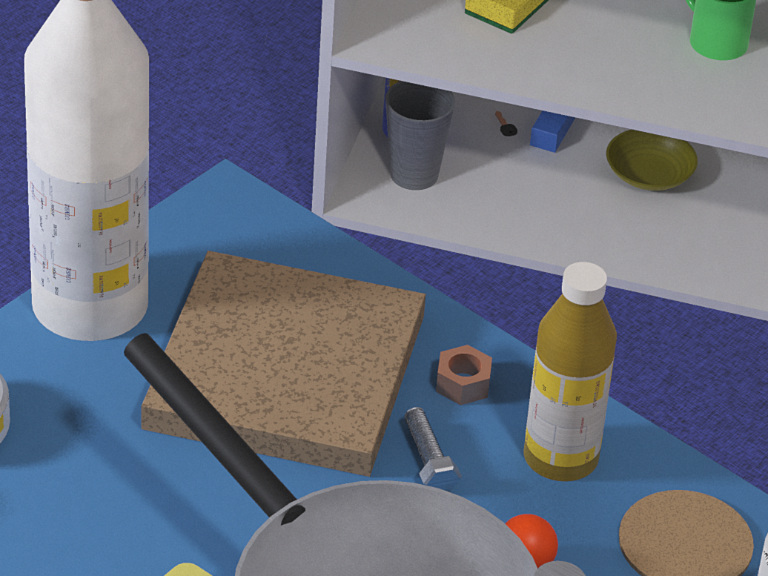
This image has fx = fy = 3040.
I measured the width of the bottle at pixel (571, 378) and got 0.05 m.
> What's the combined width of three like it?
0.15 m
